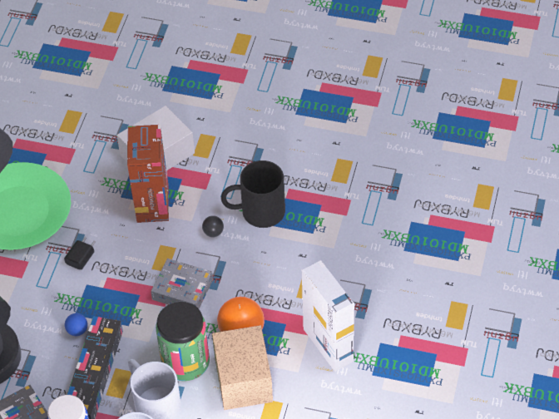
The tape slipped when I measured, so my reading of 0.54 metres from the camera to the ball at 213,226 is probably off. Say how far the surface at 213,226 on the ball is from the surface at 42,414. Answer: 0.46 metres
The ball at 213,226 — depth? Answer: 2.91 metres
